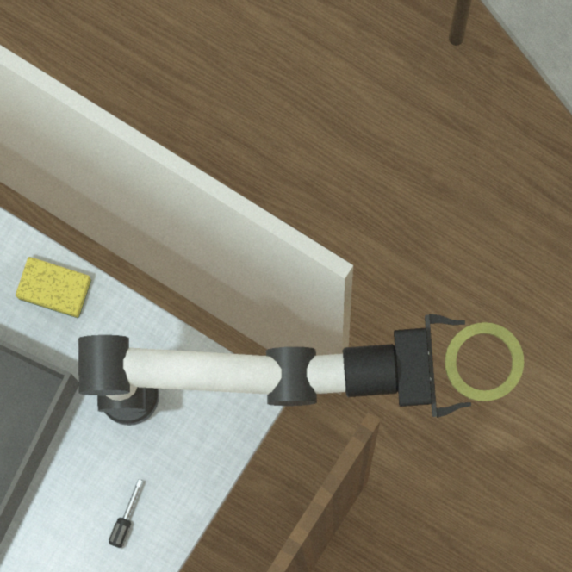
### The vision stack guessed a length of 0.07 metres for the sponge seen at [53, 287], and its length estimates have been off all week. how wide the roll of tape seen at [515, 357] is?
About 0.1 metres across.

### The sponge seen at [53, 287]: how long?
close to 0.1 metres

